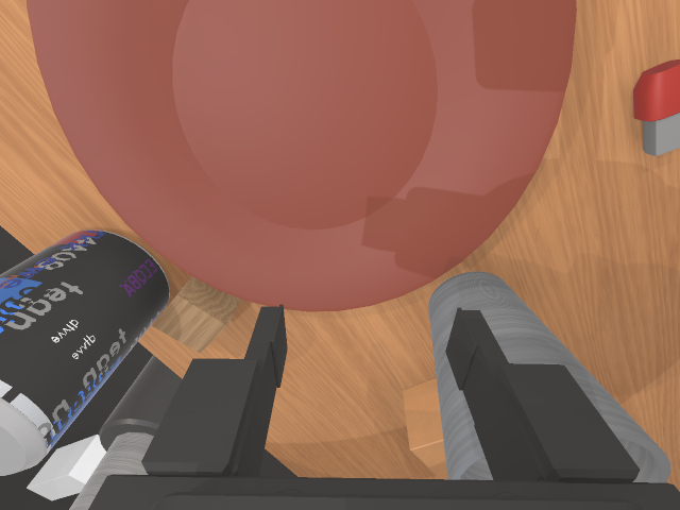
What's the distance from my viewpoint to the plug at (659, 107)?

About 5.4 in

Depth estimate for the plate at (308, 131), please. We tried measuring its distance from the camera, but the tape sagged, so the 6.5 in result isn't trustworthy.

About 6.3 in

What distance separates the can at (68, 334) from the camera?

About 5.7 in

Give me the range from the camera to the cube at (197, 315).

About 7.4 in

